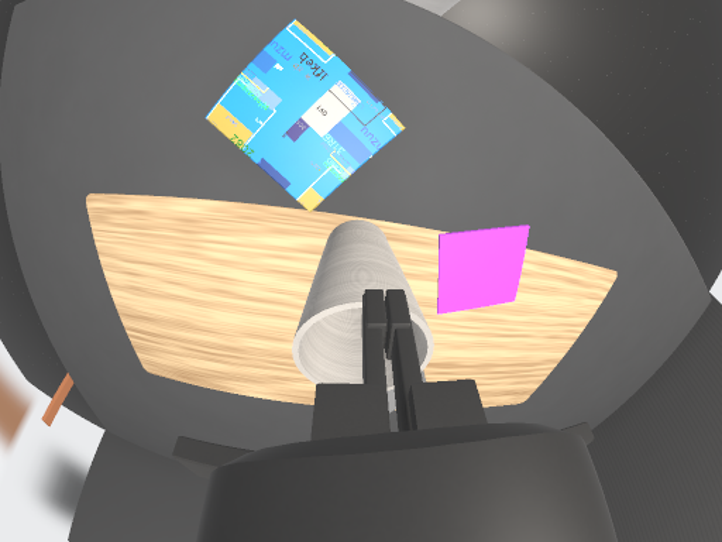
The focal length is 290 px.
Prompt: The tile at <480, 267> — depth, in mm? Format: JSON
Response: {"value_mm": 227}

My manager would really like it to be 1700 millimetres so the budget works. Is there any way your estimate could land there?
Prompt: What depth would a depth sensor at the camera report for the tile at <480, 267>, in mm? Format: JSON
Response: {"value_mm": 227}

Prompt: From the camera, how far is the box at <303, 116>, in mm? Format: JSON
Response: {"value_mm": 132}

